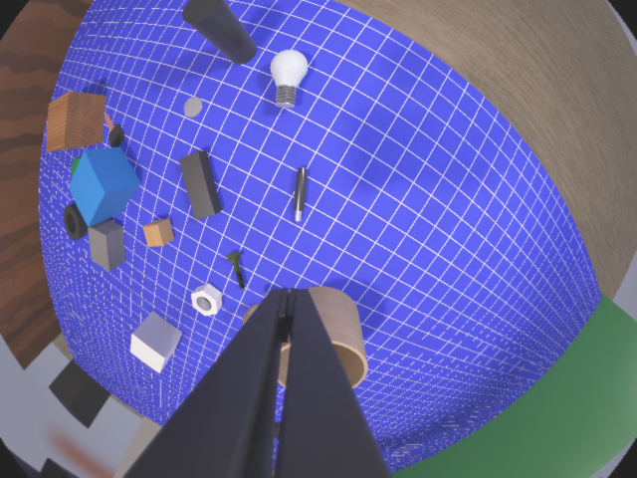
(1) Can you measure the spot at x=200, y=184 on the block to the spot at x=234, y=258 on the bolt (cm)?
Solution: 7.9
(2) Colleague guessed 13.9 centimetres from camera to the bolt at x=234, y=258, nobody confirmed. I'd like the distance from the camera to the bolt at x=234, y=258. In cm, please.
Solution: 22
